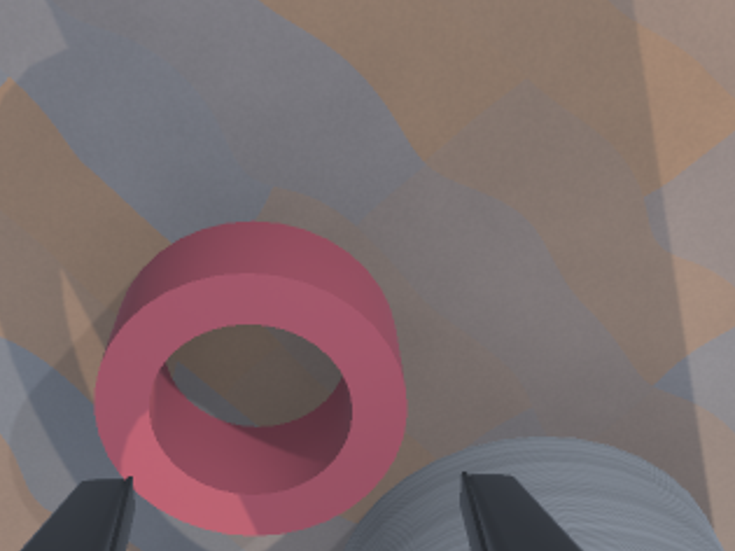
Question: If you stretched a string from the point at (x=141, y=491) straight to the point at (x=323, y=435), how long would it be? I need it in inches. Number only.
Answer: 1.2

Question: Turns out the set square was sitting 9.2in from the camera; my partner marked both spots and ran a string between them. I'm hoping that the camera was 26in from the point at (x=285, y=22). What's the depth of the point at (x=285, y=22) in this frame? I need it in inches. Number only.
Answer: 6

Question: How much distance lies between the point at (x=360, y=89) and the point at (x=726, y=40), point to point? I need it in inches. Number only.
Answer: 2.2

